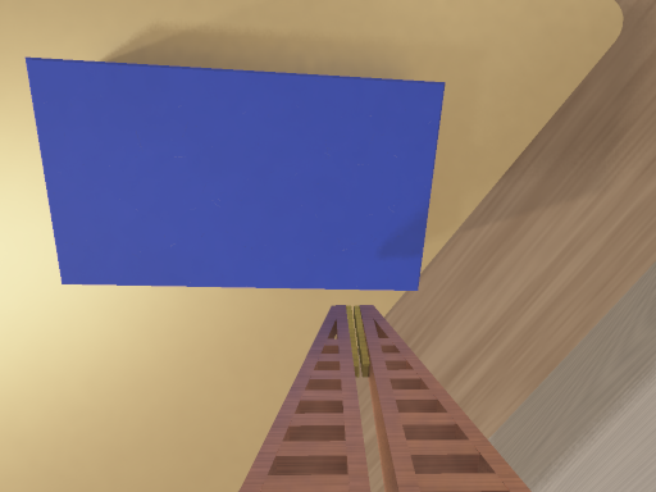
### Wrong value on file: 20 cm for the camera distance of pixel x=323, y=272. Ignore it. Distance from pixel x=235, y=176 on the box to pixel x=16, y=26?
11.6 cm

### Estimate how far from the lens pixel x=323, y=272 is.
16.9 cm

